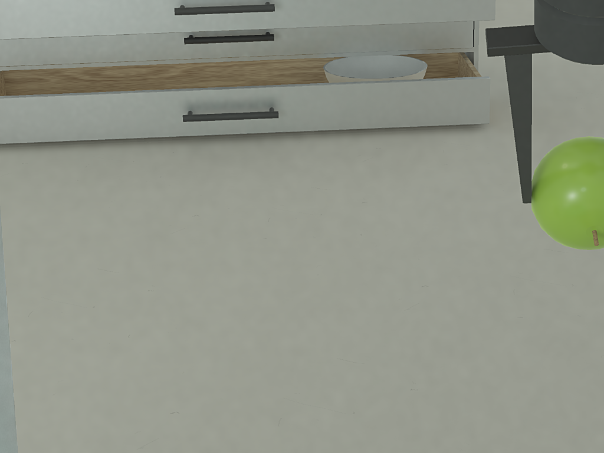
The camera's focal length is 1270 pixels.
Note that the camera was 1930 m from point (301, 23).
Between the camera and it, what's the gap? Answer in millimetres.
That 1930 m doesn't fit this picture. I'd estimate 1930 mm.
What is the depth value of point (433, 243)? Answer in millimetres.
It's about 1571 mm away.
